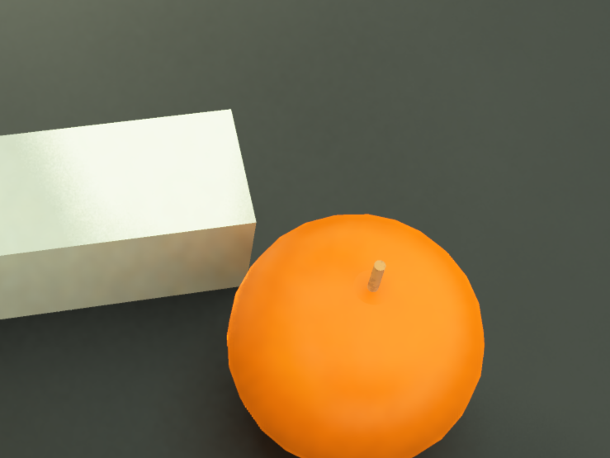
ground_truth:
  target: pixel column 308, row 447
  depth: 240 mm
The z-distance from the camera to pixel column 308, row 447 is 240 mm.
